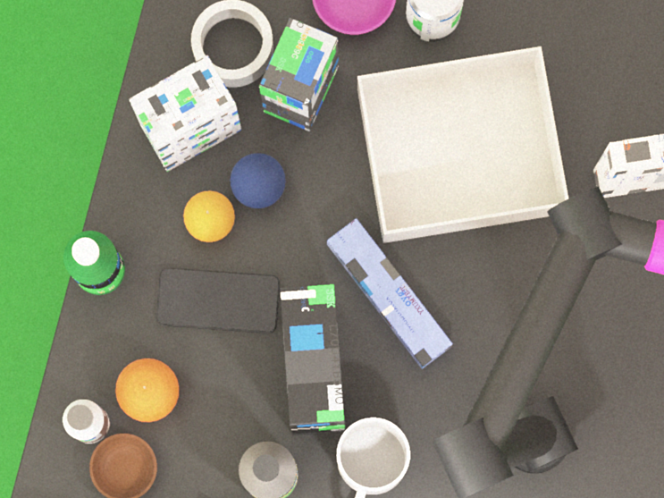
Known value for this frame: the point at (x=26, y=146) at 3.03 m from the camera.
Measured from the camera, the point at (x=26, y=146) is 3.03 m away.
